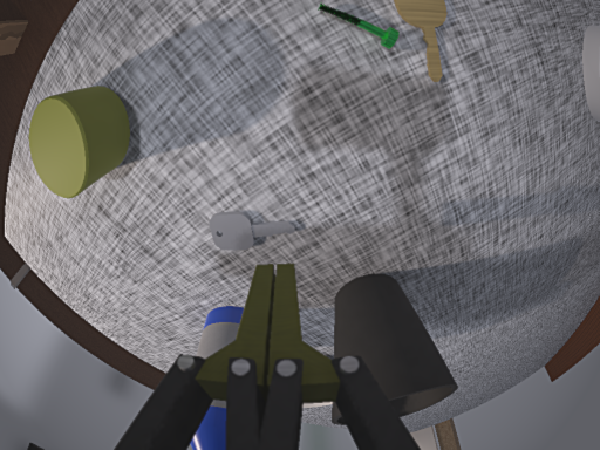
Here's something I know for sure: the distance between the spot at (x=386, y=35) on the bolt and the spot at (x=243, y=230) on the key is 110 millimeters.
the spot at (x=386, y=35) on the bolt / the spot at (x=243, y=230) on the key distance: 110 millimeters
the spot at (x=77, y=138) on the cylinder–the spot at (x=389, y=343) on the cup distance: 156 millimeters
